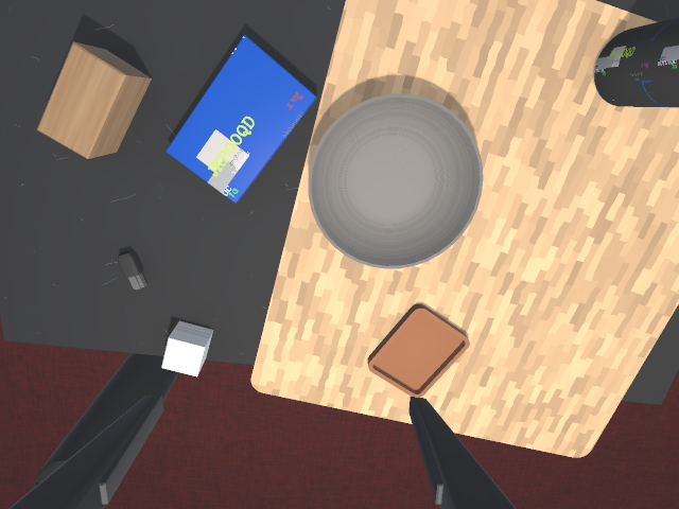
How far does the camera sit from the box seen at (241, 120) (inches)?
14.8 inches
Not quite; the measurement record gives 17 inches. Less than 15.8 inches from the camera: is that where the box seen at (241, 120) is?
no
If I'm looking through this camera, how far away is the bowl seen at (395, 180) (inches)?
18.9 inches
